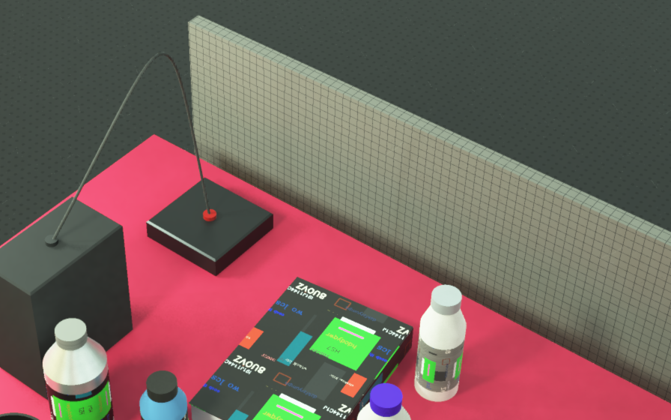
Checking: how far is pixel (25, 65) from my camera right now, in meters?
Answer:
Around 3.08 m.
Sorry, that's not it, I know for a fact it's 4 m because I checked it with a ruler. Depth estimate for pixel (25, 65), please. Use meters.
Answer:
4 m from the camera.
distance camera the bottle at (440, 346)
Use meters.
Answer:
1.79 m from the camera.
